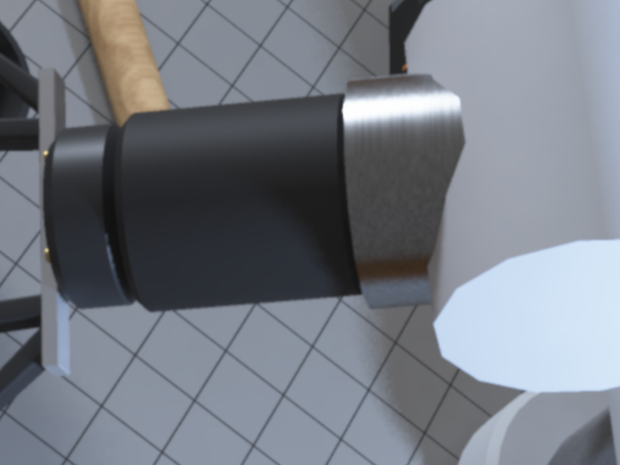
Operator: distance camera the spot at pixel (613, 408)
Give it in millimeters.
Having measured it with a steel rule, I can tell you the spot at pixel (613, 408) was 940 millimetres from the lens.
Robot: 940 millimetres
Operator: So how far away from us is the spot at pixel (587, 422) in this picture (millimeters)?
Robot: ~987 millimetres
